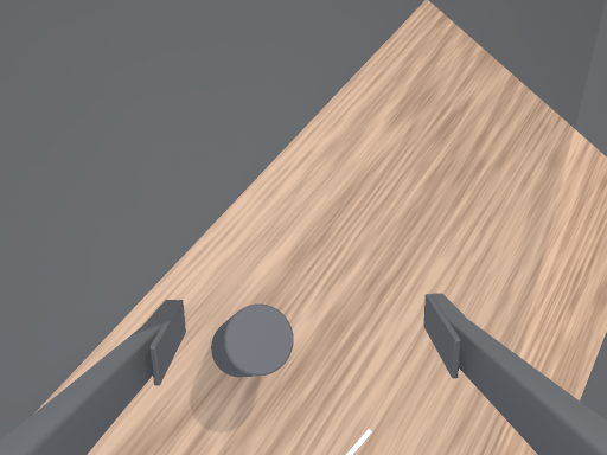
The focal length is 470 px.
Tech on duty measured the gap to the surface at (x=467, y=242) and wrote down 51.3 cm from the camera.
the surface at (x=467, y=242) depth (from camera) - 51.3 cm
